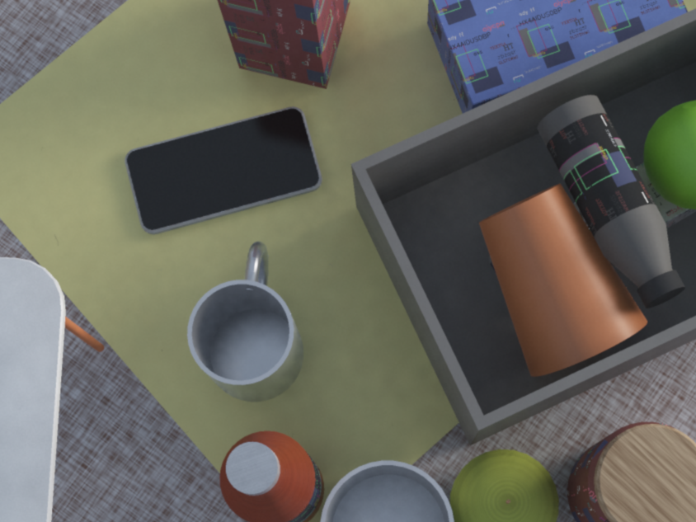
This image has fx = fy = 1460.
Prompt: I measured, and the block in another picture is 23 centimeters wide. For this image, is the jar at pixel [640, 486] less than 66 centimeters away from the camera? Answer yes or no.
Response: no

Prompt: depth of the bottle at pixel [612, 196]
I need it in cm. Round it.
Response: 98 centimeters

